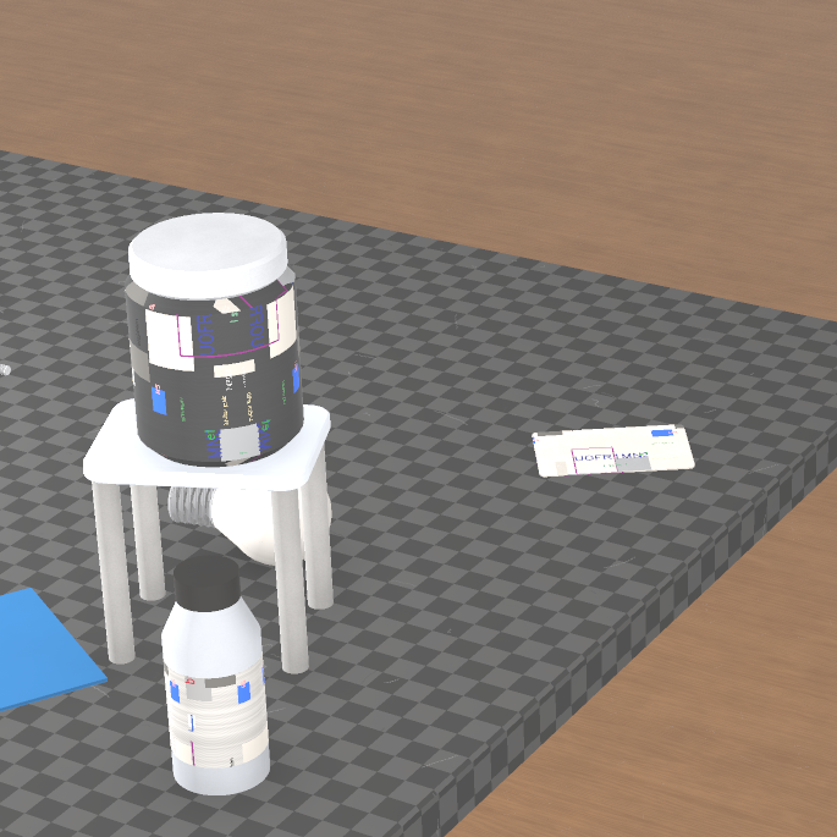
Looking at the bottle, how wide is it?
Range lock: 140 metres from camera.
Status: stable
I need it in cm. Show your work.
140 metres can't be right, so I'll go by the picture.
Distance ~ 139.7 cm
Edge pixels: (165, 678), (263, 671)
Apparent span = sqrt((263 - 165)**2 + (678 - 671)**2) = 98 px
Focal length ~ 3060 px
Real span = distance * apparent span / focal length = 139.7 * 98 / 3060 = 4.5 cm
